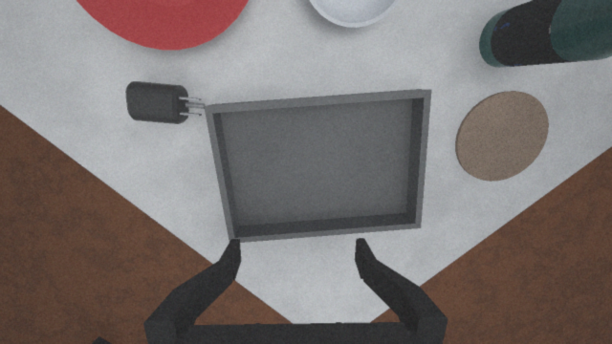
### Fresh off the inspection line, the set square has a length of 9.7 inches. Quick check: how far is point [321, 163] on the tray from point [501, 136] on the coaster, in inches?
About 7 inches

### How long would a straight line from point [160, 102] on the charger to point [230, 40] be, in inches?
About 3.1 inches

